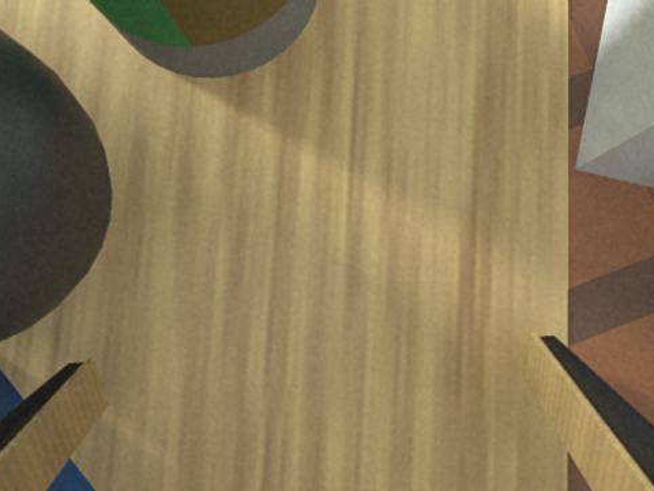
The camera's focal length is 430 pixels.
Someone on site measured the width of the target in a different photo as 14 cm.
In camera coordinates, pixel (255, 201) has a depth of 11.3 cm.
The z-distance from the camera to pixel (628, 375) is 10.2 cm.
